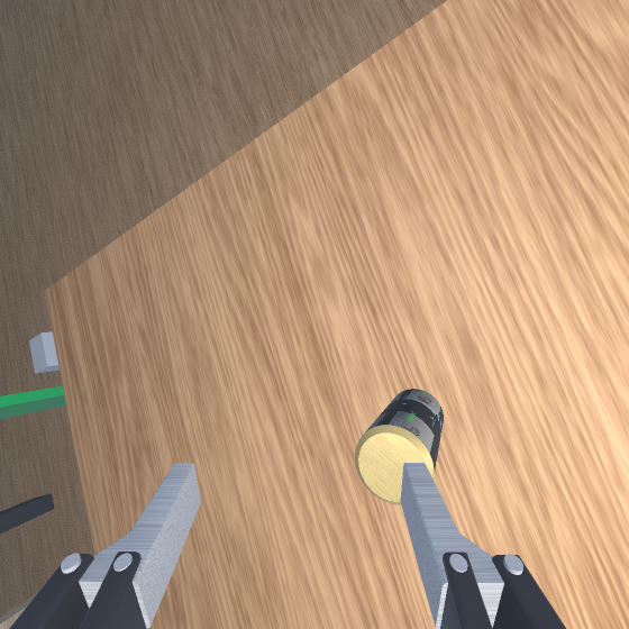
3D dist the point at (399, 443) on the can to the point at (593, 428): 19 cm.
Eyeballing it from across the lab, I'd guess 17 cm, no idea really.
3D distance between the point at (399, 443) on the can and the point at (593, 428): 19 cm.
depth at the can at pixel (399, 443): 21 cm.
